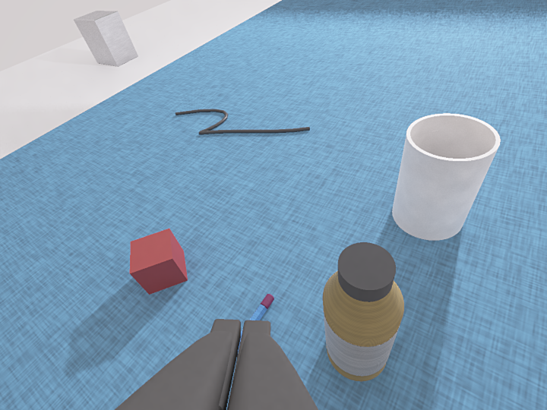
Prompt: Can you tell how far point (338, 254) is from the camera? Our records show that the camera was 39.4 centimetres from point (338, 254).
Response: 39.4 centimetres

